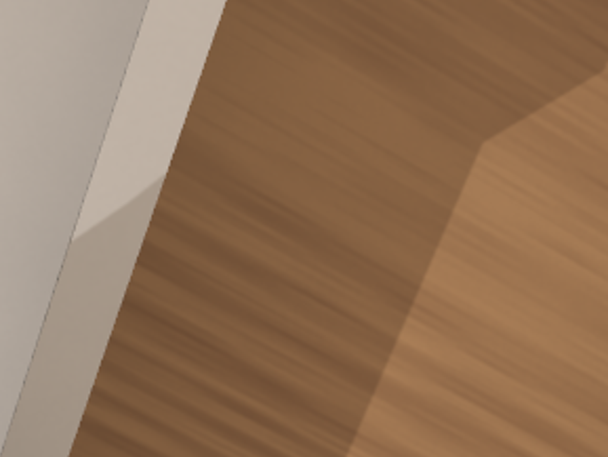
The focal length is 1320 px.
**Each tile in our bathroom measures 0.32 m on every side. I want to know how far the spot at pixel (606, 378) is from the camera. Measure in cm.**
16.4 cm

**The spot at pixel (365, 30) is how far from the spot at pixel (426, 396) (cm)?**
4.7 cm

